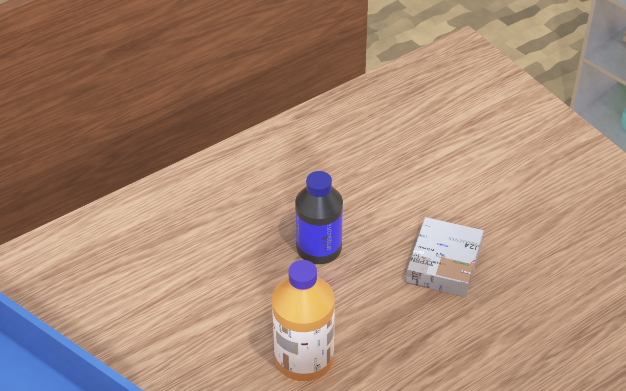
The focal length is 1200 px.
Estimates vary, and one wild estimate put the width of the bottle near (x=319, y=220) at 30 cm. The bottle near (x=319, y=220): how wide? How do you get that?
Distance from the camera ≈ 143.2 cm
Edges: (296, 217), (342, 217)
Span in the image = 342 - 296 = 46 px
Physical span = distance from the camera * span in the image / focal length = 143.2 * 46 / 1200 = 5.5 cm
